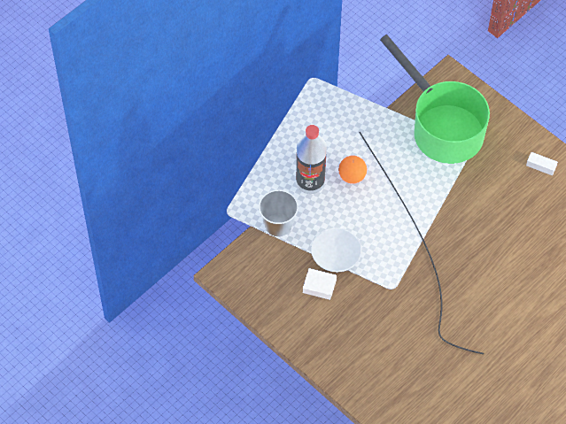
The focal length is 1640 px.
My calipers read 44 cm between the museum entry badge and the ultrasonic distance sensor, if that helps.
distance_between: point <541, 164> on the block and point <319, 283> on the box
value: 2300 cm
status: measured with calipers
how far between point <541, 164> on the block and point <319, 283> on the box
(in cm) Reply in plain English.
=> 2300 cm can't be right. It looks like about 61 cm.
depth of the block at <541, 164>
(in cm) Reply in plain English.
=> 380 cm.
